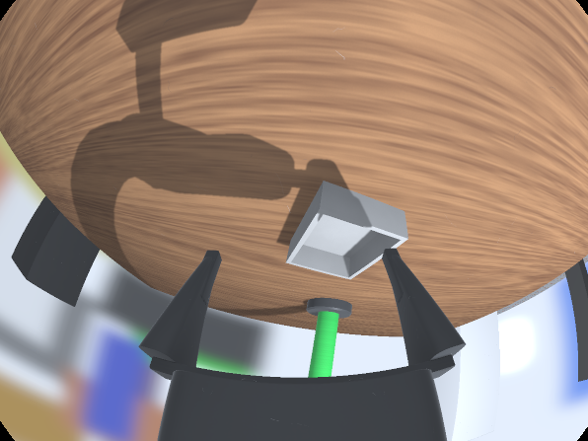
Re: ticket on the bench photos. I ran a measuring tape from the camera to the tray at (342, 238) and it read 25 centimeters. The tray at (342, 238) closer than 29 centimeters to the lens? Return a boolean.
True

